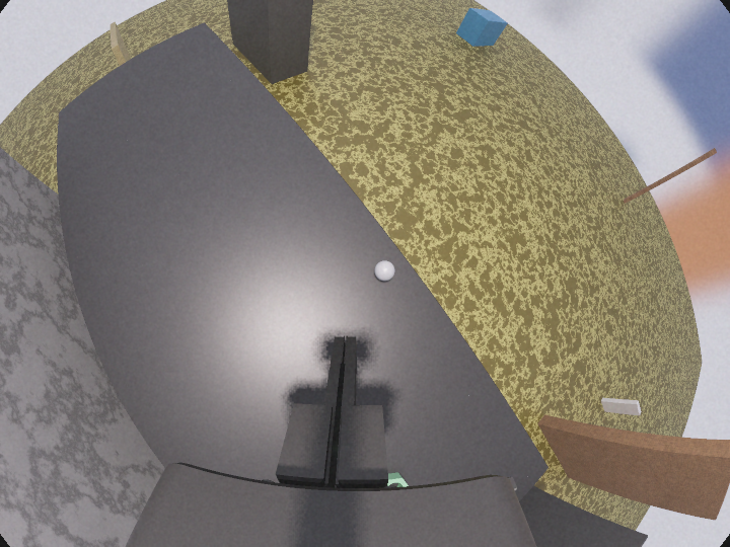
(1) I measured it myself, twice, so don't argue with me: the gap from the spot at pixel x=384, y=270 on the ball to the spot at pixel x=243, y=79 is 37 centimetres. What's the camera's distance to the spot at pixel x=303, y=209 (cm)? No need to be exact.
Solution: around 30 centimetres
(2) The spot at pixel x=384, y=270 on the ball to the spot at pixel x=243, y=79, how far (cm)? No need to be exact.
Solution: 37 centimetres
